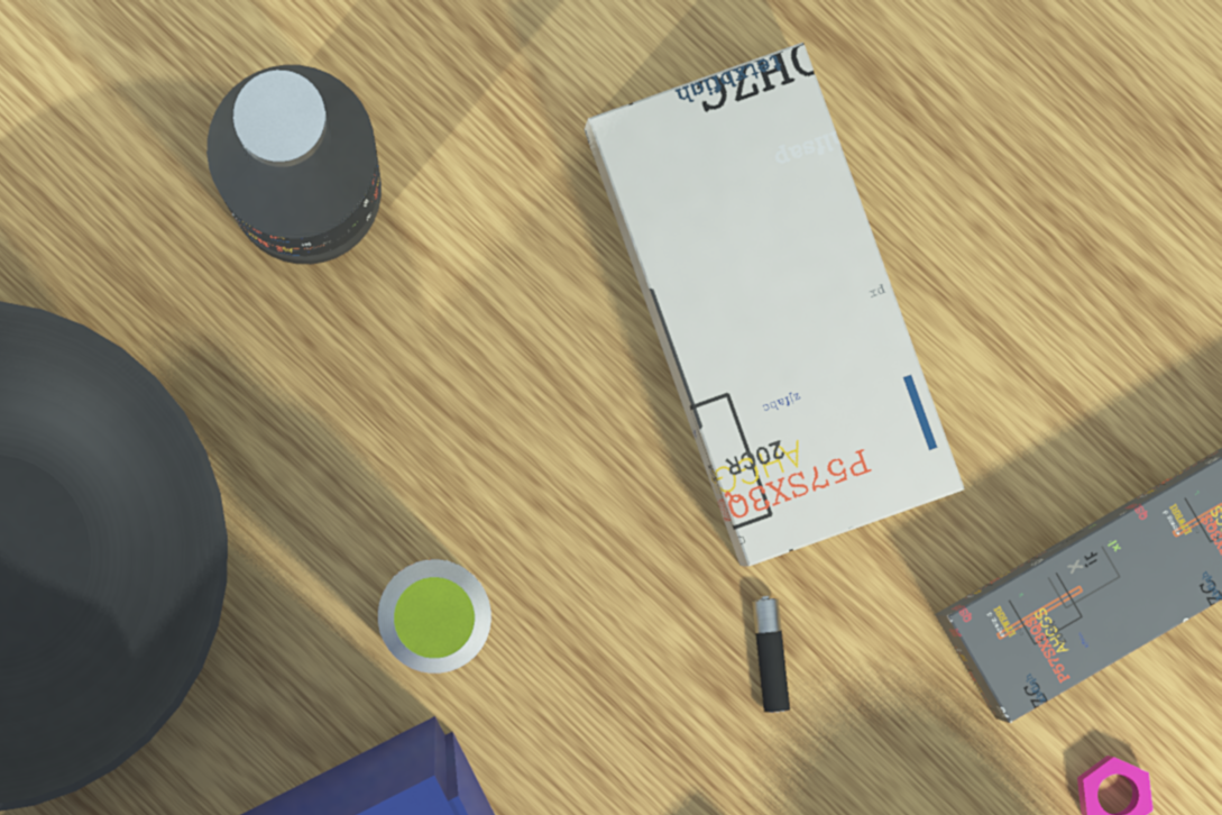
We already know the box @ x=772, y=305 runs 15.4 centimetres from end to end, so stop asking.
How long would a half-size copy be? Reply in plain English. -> It works out to 7.7 centimetres.
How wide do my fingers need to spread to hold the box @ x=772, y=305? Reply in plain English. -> 7.7 centimetres wide.
